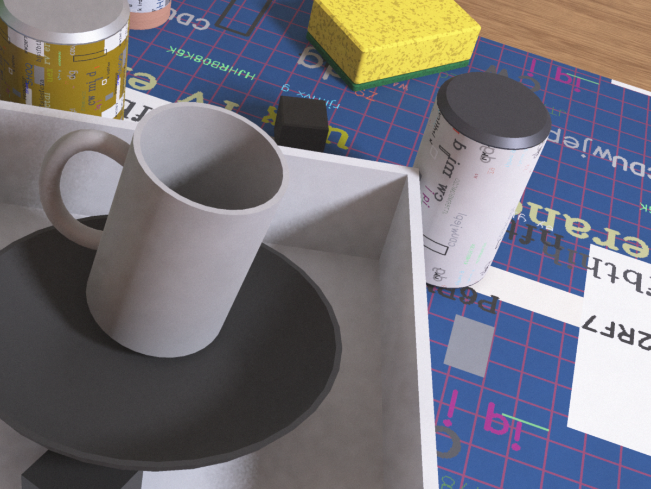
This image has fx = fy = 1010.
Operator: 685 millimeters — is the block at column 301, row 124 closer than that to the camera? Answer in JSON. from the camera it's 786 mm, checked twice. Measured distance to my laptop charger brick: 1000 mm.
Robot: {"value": false}
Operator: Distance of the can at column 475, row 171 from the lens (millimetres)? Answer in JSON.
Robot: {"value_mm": 657}
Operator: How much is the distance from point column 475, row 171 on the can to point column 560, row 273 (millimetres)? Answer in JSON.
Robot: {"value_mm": 163}
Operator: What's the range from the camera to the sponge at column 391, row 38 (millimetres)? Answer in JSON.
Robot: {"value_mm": 878}
